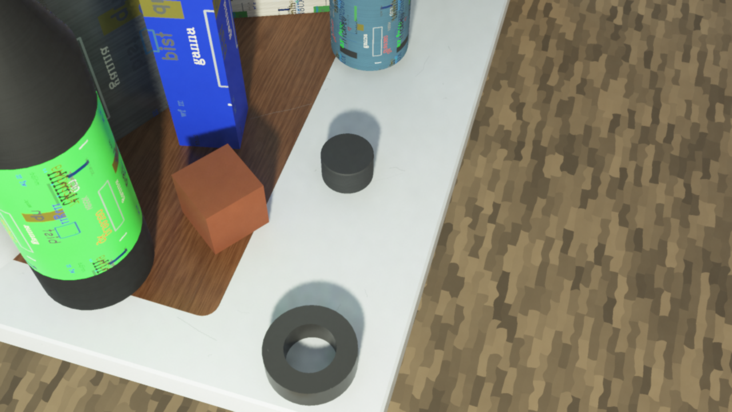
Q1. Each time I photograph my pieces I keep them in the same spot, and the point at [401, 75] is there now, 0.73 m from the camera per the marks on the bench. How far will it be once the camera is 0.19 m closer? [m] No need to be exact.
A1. 0.54

